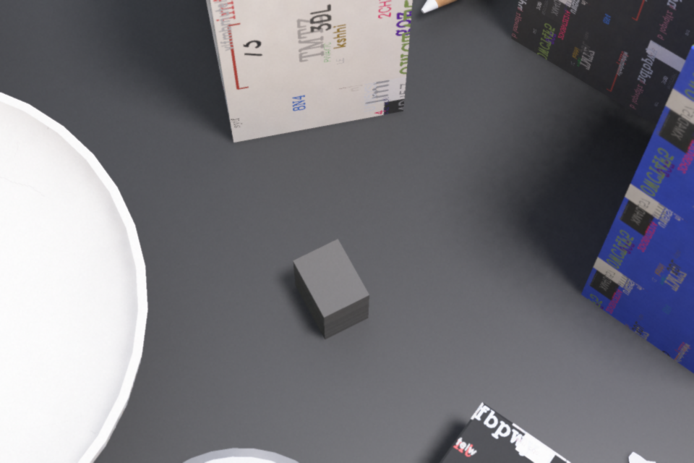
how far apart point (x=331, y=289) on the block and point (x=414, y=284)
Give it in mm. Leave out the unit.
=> 43
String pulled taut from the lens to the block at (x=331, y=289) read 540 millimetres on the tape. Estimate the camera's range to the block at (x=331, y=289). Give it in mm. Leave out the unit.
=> 540
